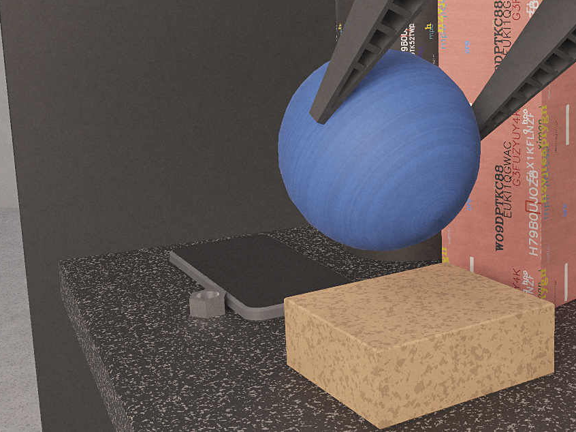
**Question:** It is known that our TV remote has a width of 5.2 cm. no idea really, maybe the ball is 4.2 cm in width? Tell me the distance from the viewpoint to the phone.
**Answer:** Approximately 57.9 cm

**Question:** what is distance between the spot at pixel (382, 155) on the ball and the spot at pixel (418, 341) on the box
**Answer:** Approximately 13.8 cm

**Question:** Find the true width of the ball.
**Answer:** Approximately 6.4 cm

